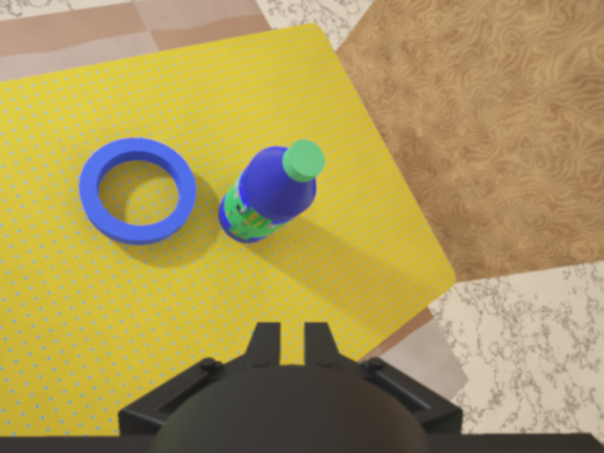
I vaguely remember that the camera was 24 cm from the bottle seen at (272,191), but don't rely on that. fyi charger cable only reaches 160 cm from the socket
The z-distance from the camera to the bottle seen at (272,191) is 31.2 cm.
